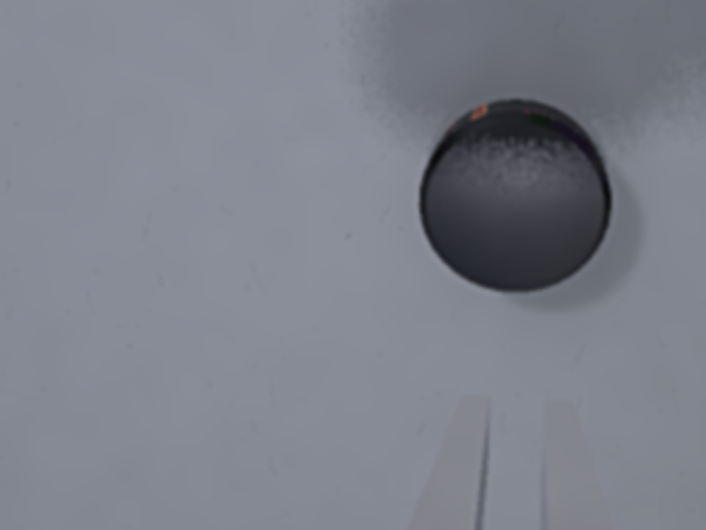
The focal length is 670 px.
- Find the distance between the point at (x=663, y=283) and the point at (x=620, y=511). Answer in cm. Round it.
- 15 centimeters.
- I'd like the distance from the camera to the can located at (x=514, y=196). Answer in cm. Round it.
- 28 centimeters.
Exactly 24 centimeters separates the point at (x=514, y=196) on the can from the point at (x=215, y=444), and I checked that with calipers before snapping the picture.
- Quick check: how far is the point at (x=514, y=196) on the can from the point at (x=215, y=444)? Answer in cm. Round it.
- 24 centimeters.
